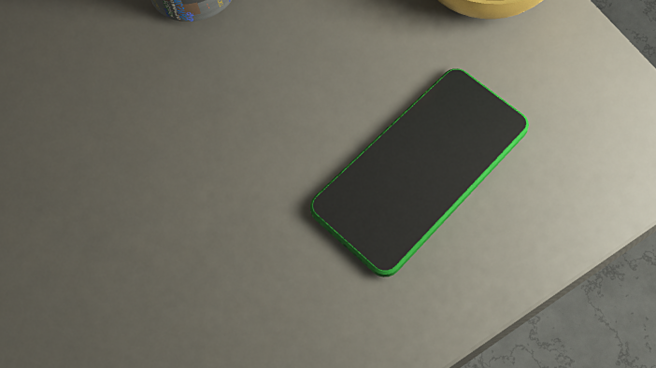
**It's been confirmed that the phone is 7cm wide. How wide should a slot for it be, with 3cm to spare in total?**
10cm

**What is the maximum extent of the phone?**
approximately 14.6cm

